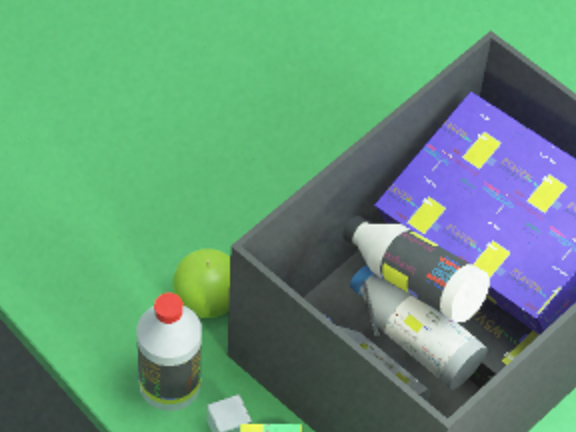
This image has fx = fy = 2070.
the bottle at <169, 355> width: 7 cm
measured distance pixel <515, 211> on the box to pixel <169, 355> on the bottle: 42 cm.
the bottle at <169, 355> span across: 7 cm.
